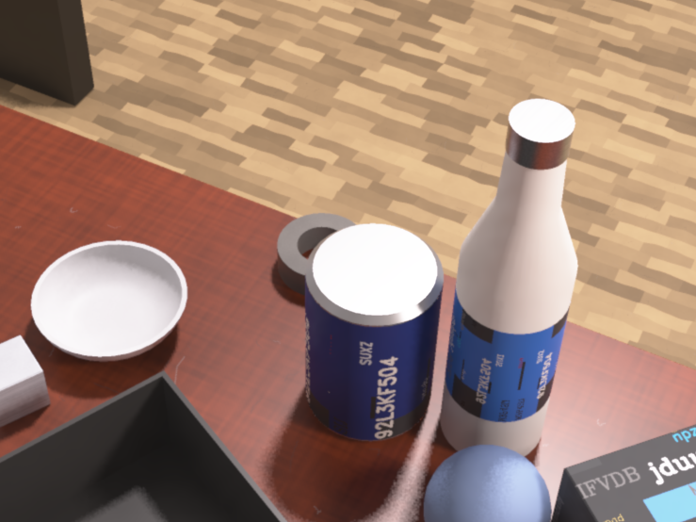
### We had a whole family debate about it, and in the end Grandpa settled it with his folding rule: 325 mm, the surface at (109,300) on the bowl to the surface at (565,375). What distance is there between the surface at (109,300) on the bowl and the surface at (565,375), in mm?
325 mm

